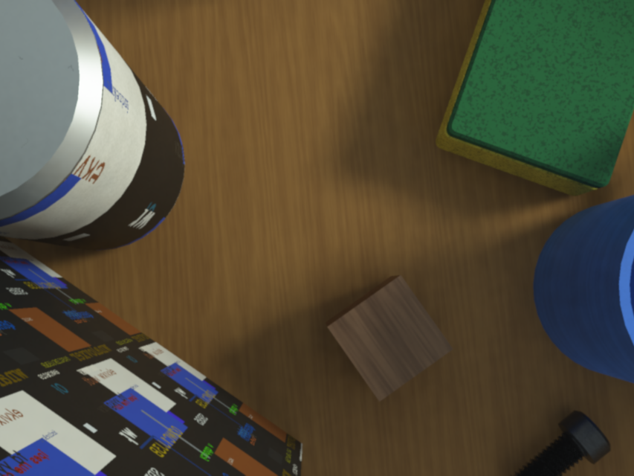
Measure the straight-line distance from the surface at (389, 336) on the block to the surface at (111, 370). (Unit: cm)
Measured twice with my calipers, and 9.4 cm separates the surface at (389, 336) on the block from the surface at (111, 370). 9.4 cm
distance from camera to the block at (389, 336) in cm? ~25.1 cm
